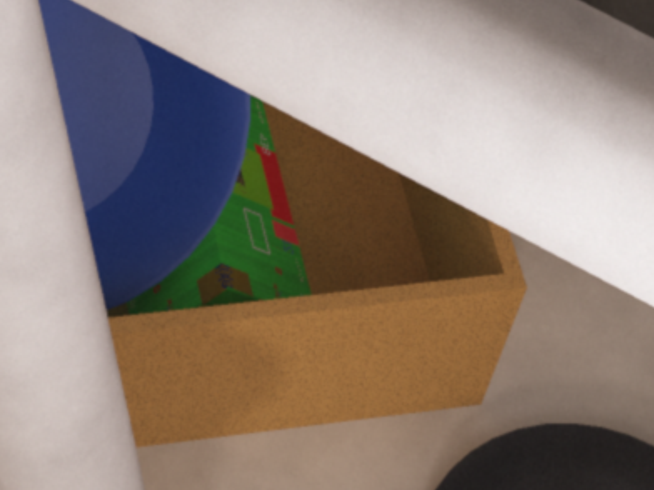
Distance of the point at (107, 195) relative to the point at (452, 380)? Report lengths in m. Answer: Just about 0.213 m.
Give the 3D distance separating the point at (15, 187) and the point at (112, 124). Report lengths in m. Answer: approx 0.46 m
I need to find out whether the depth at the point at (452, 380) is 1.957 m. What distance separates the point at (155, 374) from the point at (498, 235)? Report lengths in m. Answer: It's about 0.191 m.
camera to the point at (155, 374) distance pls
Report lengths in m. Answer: Roughly 1.129 m.
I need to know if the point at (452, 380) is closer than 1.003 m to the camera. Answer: No
